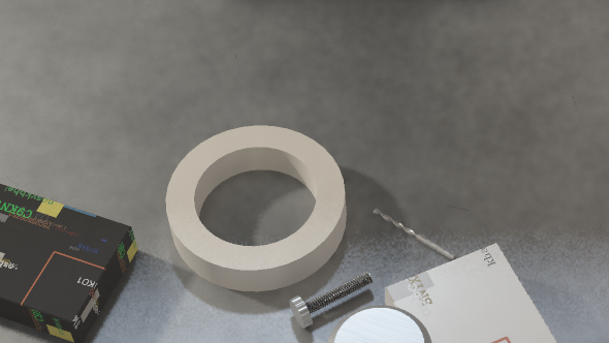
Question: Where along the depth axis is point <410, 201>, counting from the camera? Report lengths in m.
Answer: 0.943

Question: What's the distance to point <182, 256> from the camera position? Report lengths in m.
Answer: 0.926

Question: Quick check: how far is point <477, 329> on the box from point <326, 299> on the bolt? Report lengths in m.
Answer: 0.096

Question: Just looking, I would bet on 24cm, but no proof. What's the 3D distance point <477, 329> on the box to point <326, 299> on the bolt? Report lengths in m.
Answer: 0.096

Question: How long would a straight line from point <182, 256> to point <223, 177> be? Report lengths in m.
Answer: 0.064

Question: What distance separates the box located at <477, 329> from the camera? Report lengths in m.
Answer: 0.85

